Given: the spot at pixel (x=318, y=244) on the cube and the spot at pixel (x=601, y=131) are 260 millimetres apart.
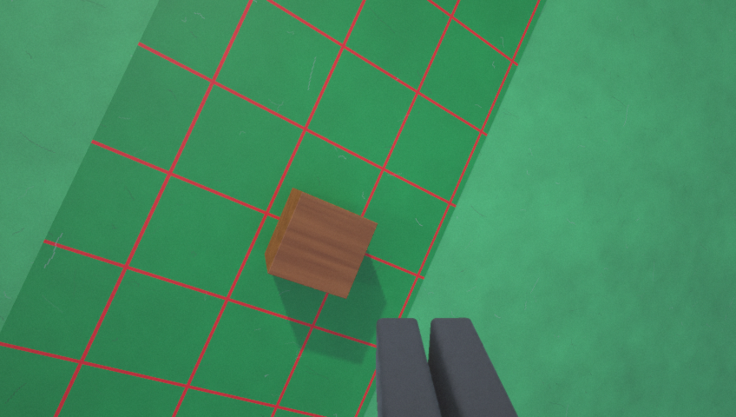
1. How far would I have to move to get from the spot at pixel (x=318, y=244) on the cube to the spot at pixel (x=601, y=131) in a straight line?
260 millimetres
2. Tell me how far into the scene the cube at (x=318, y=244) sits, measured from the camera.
186 millimetres
